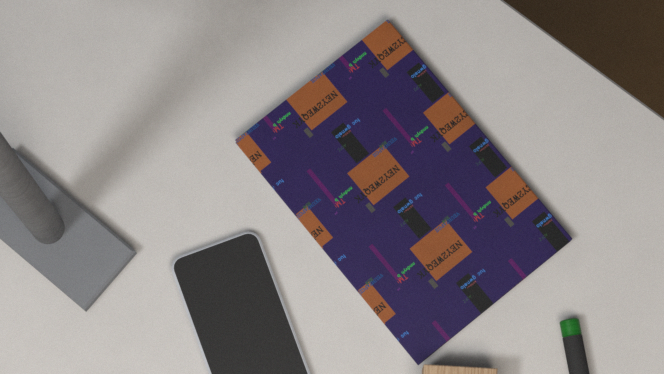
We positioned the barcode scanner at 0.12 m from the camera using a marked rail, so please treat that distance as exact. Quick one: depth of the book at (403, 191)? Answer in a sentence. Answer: The camera is separated from the book at (403, 191) by 1.72 m.
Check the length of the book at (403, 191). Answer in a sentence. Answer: The span of the book at (403, 191) along its longest direction is 0.23 m.
